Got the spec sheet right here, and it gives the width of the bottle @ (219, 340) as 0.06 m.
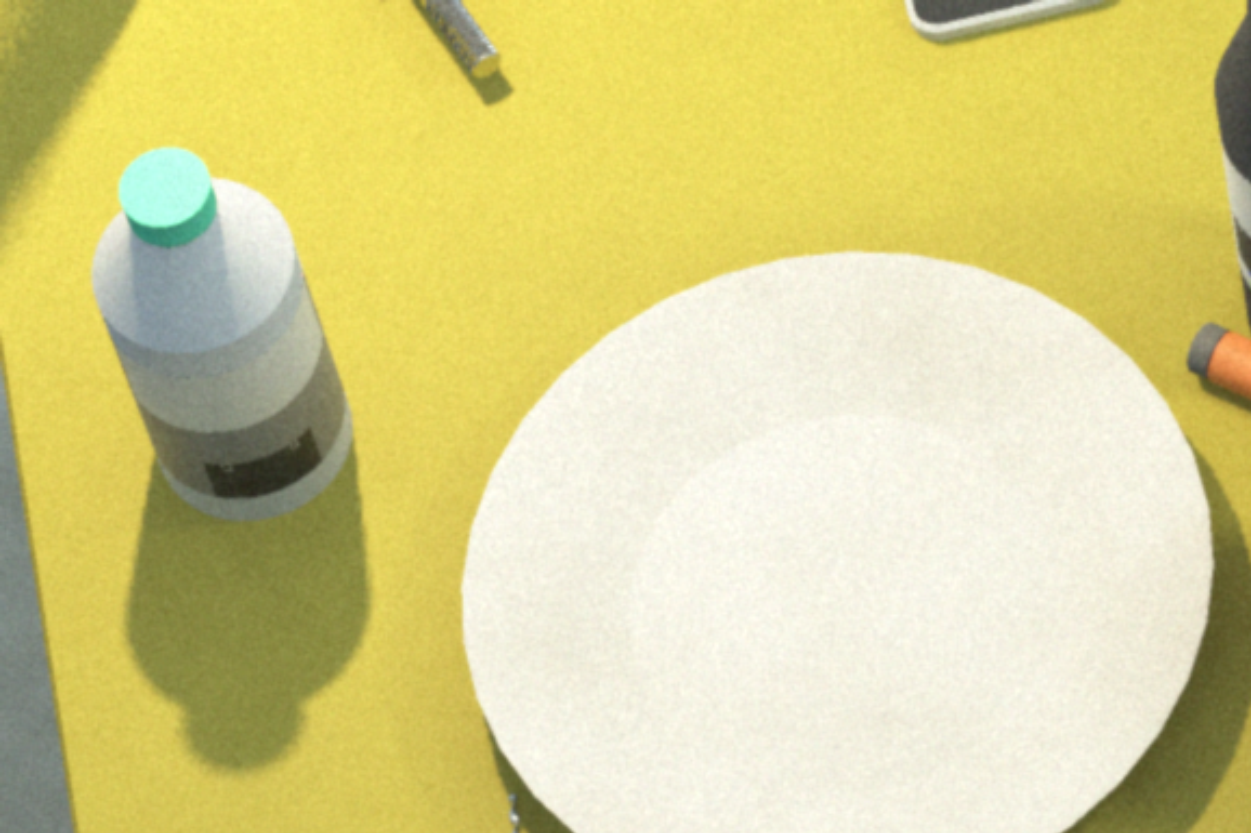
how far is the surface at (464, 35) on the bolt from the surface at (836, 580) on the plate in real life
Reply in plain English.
The vector from the surface at (836, 580) on the plate to the surface at (464, 35) on the bolt has a length of 0.23 m.

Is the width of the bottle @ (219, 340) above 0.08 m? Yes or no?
no

